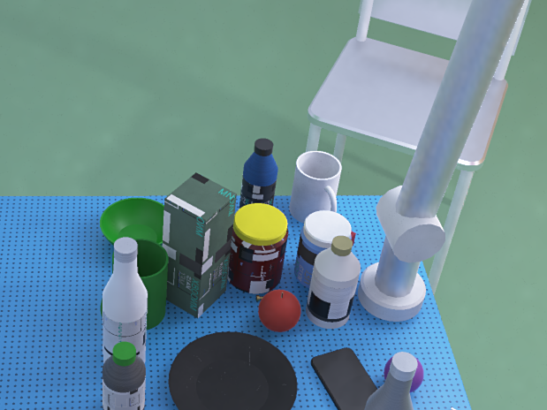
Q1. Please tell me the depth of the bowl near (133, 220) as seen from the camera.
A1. Roughly 1.6 m.

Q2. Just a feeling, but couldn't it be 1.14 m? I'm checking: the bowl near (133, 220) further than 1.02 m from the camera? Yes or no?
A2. Yes.

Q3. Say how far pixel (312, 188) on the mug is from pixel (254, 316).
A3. Roughly 0.25 m.

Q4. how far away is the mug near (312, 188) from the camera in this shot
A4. Roughly 1.59 m.

